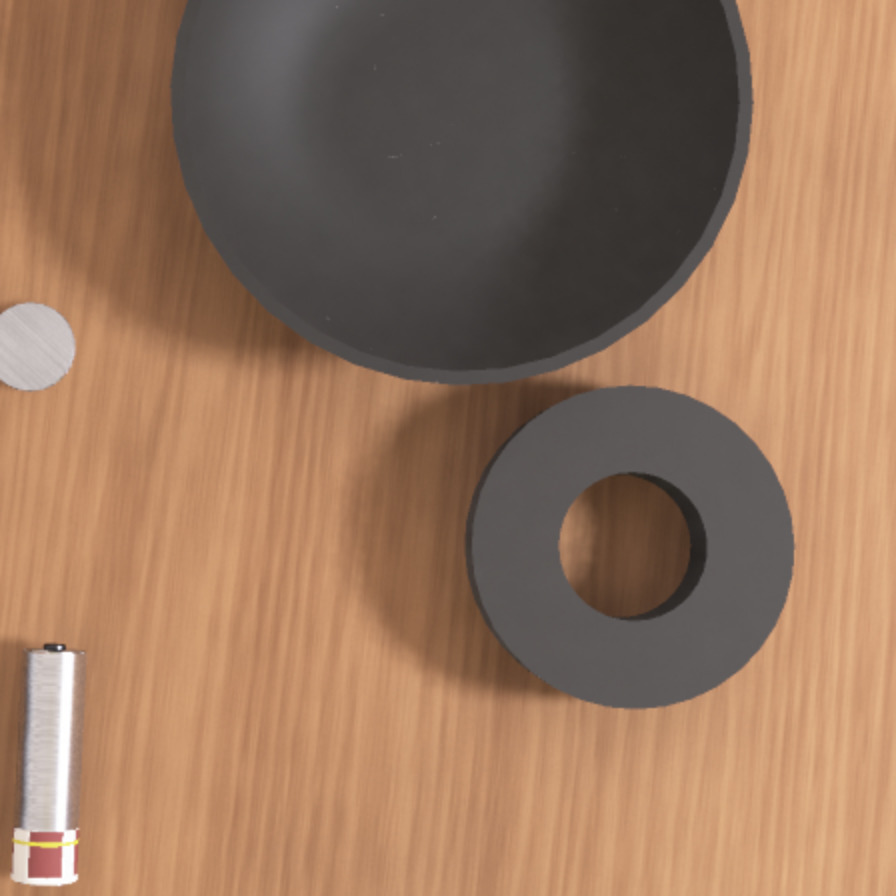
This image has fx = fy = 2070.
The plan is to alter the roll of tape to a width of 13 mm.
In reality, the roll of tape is 71 mm wide.
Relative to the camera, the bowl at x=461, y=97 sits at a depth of 468 mm.
